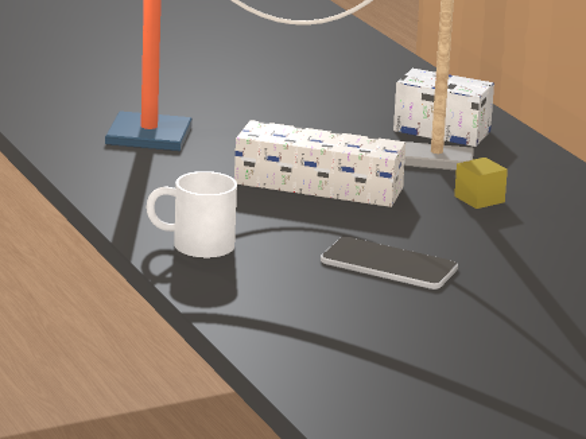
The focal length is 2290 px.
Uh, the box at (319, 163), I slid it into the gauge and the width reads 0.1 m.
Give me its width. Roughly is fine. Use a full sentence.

The true width of the box at (319, 163) is 0.1 m.

